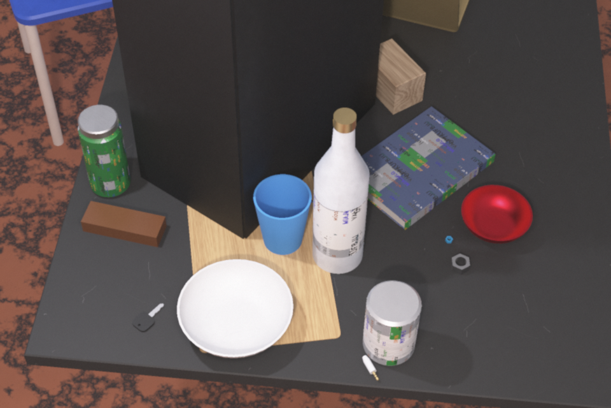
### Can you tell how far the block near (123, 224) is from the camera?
Approx. 1.69 m

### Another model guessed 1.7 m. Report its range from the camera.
Approx. 1.69 m

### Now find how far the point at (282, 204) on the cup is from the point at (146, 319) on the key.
Approx. 0.27 m

